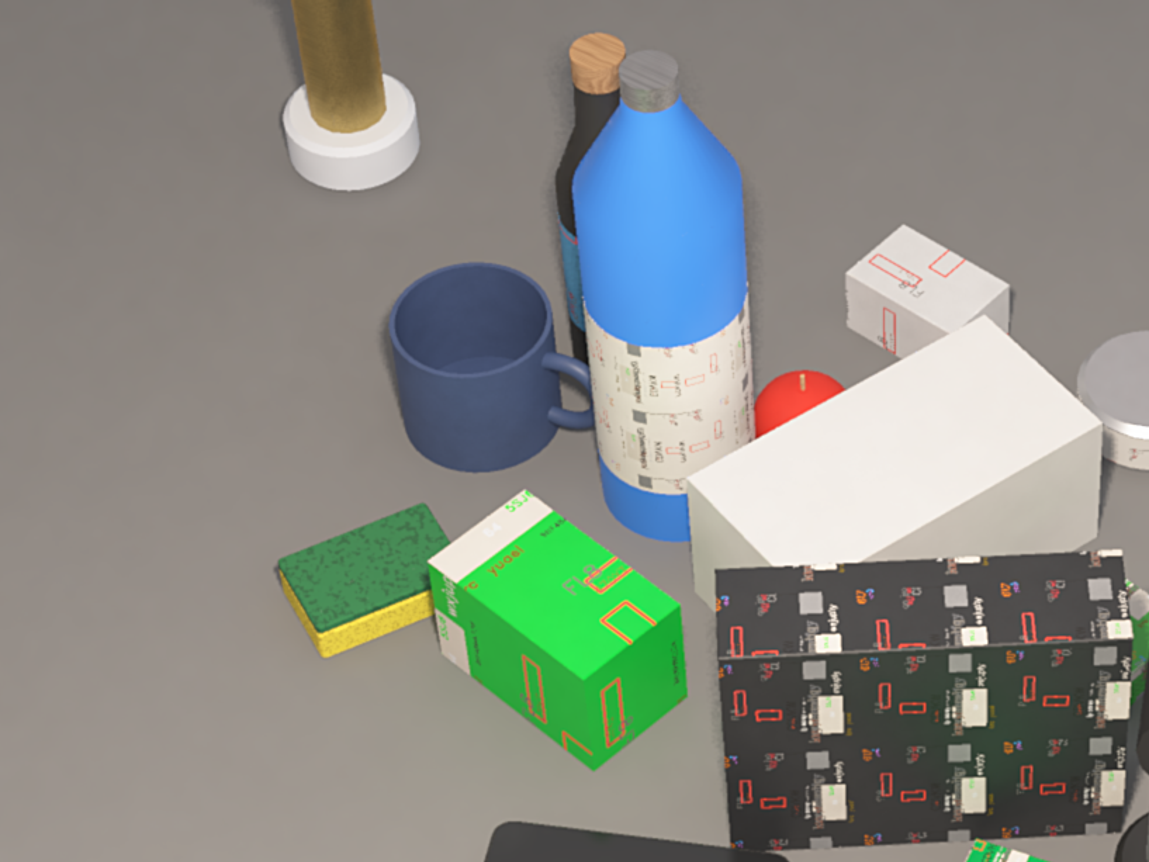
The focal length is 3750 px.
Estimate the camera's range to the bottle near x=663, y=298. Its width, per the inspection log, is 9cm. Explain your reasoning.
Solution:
Actual size = 9.0 cm (as stated)
Endpoints: (584, 300), (747, 291)
Apparent size = √((747 − 584)² + (300 − 291)²) = 163 px
Depth = focal length × actual size / apparent size = 3750 × 9.0 / 163 = 207.1 cm
